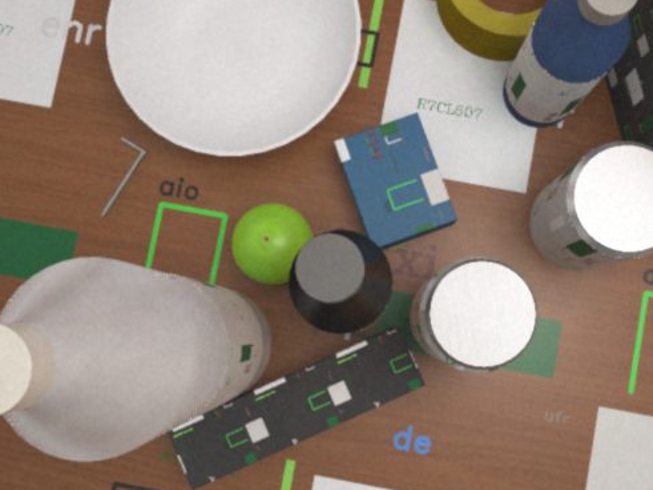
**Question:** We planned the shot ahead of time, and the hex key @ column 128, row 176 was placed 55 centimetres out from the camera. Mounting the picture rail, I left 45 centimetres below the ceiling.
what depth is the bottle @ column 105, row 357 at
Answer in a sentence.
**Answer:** Along the camera's viewing axis, the bottle @ column 105, row 357 is 26.1 centimetres out.

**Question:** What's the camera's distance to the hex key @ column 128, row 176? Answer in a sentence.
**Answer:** The camera is separated from the hex key @ column 128, row 176 by 55 centimetres.

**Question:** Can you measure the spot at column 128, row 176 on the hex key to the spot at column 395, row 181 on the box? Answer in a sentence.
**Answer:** From the spot at column 128, row 176 on the hex key to the spot at column 395, row 181 on the box it is 21.2 centimetres.

